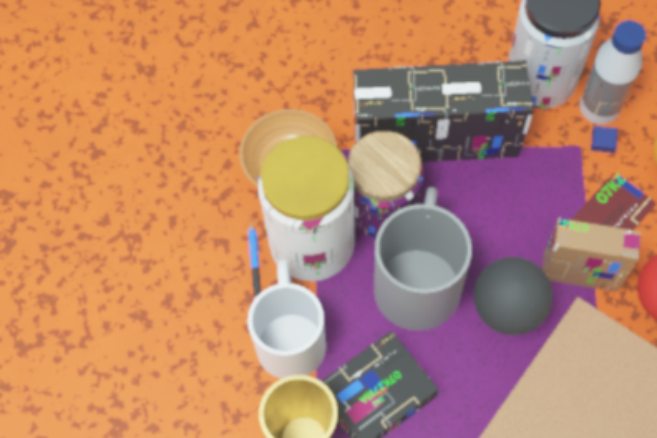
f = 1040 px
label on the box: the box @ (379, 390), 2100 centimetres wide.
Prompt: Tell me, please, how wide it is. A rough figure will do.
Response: About 9 centimetres, going by the photo. Is 2100 centimetres a typo?

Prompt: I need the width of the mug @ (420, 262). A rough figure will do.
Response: 9 centimetres

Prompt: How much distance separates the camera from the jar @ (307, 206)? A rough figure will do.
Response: 89 centimetres

